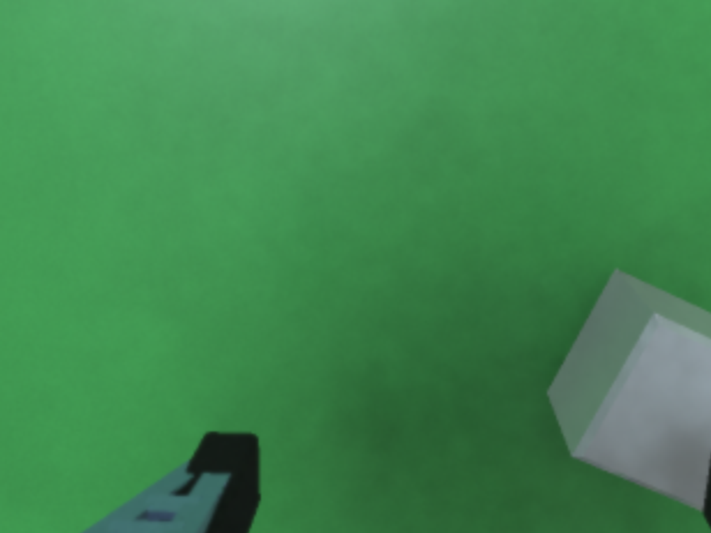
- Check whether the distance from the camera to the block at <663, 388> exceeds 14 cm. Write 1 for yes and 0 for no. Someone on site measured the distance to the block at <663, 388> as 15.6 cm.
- 1
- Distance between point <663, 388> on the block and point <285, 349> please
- 8.5 cm
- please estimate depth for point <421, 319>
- 19.1 cm
